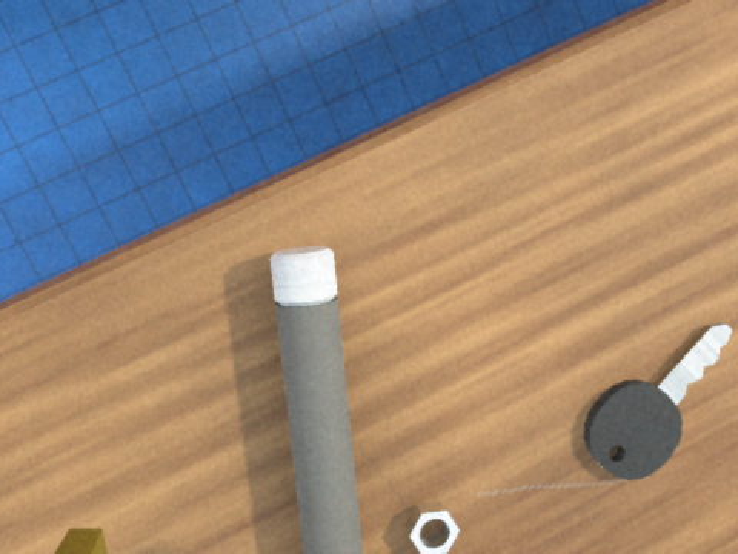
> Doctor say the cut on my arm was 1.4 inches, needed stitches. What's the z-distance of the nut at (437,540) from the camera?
6.9 inches.
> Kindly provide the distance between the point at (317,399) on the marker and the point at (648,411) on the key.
3.1 inches.
